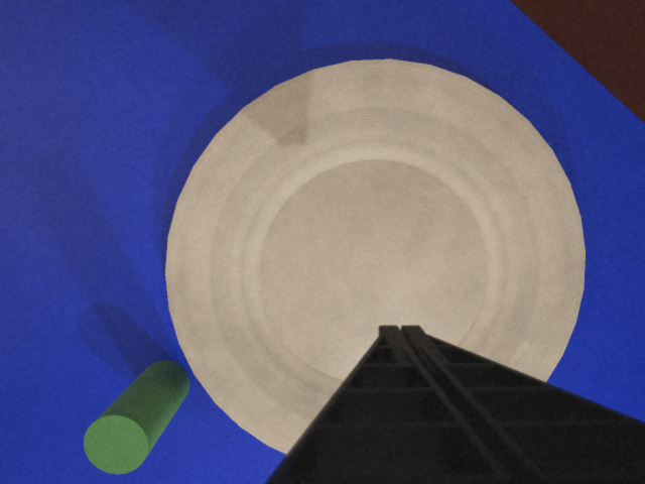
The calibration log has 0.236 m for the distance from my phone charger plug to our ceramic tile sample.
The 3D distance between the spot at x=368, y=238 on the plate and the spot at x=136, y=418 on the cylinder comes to 0.165 m.
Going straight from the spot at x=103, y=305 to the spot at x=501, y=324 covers 0.265 m.
